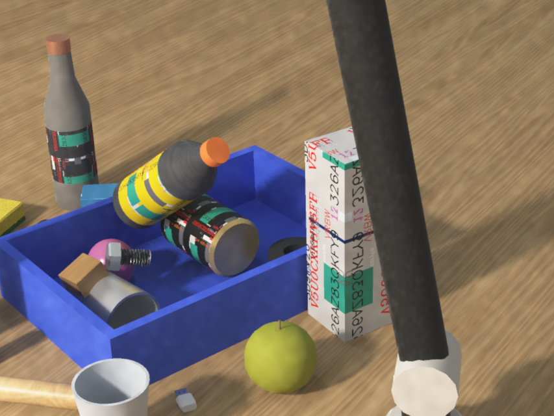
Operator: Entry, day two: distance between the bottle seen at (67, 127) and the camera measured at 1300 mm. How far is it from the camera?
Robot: 1300 mm
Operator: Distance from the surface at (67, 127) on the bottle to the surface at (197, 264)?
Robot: around 229 mm
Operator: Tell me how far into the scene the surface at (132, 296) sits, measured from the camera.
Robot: around 1123 mm
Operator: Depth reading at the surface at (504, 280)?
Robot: around 1186 mm
